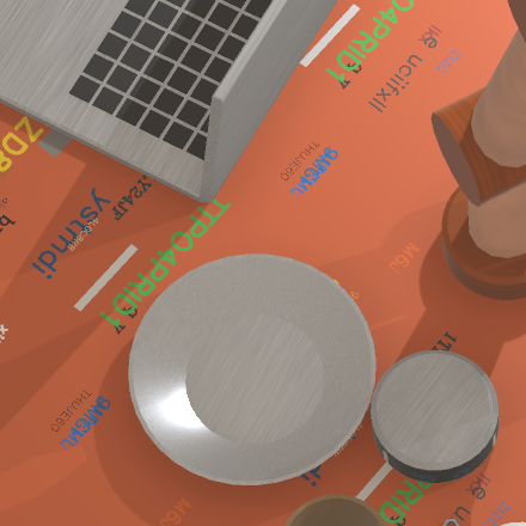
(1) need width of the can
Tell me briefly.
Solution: 0.08 m wide.
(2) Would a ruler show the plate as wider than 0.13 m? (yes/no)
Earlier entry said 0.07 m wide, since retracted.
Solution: Yes
